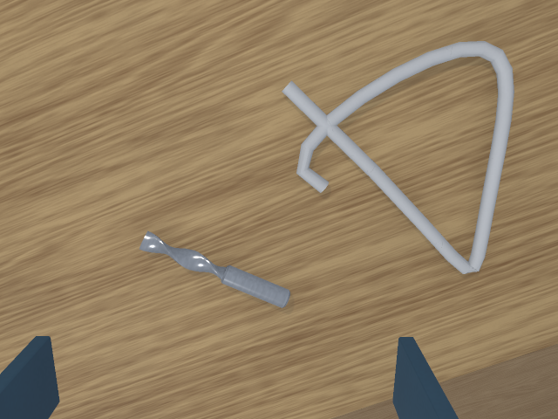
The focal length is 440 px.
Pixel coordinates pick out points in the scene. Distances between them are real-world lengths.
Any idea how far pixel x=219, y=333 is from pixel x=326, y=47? 15 cm
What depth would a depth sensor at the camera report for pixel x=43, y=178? 21.1 cm
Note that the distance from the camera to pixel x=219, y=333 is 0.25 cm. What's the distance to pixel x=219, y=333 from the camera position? Roughly 23.2 cm. The 0.25 cm figure must have the wrong number or unit.
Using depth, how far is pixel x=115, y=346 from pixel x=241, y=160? 12 cm
